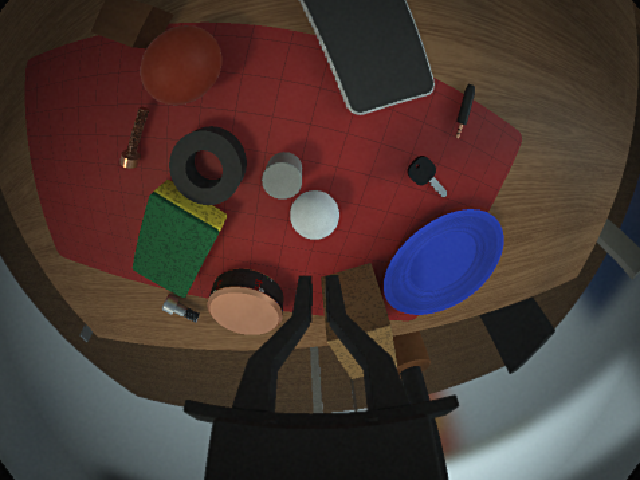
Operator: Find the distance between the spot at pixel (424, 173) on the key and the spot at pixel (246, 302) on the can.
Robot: They're about 0.21 meters apart.
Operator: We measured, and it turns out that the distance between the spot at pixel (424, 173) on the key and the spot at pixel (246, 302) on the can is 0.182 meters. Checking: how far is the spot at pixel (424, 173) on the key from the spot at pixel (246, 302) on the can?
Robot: I get 0.182 meters.
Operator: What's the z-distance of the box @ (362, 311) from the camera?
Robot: It's 0.184 meters away.
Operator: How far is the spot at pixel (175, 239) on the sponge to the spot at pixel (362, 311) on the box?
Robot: 0.155 meters
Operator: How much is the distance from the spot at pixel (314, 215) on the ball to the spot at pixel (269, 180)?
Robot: I get 0.036 meters.
